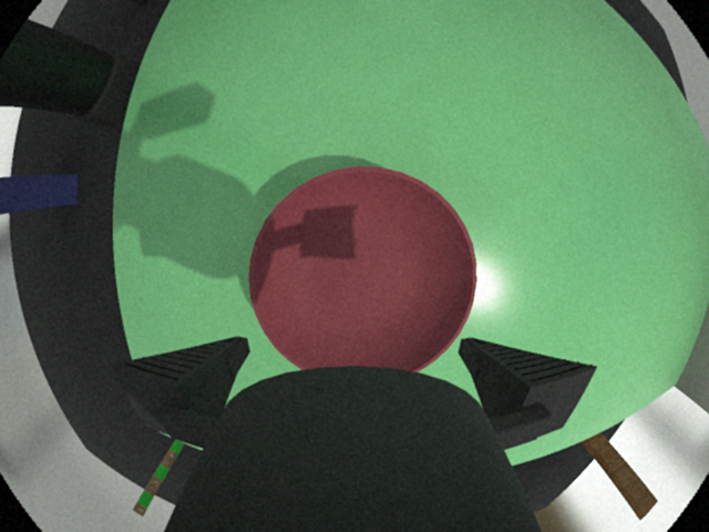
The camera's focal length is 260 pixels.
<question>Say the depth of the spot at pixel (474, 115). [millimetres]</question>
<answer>156 mm</answer>
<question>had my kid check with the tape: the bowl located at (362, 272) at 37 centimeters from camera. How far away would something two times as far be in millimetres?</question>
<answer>740 mm</answer>
